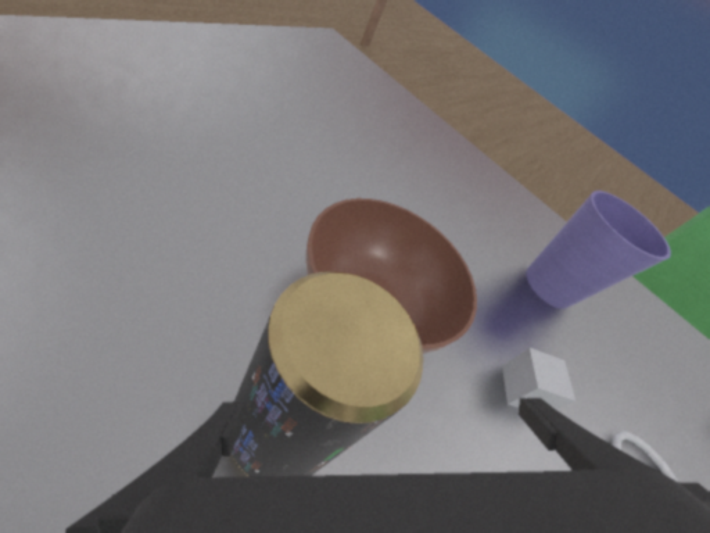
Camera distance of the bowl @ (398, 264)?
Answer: Along the camera's viewing axis, the bowl @ (398, 264) is 35.1 cm out.
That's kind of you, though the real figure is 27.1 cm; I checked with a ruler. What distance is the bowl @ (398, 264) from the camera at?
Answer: Along the camera's viewing axis, the bowl @ (398, 264) is 27.1 cm out.
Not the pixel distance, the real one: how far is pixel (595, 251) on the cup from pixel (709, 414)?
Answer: A string stretched from pixel (595, 251) on the cup to pixel (709, 414) would measure 18.4 cm.
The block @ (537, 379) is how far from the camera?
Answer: The block @ (537, 379) sits 22.8 cm from the camera.
